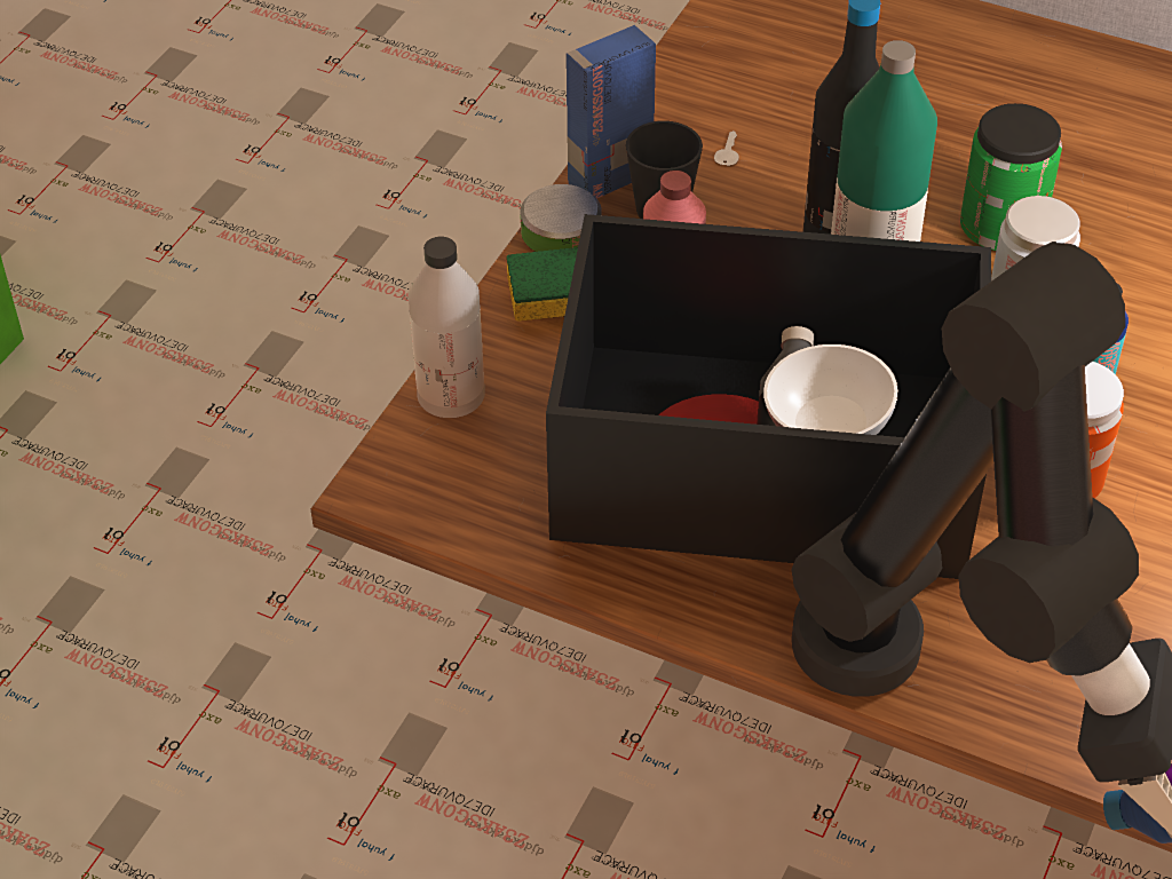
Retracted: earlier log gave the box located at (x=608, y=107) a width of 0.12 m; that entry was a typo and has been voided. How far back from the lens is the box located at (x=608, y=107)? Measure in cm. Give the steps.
True span ≈ 9.5 cm
Edges: (567, 111), (654, 111)
Span in pixels = 654 - 567 = 87 px
Focal length ≈ 2140 px
Distance = focal length * true span / span in pixels = 2140 * 9.5 / 87 = 233.7 cm
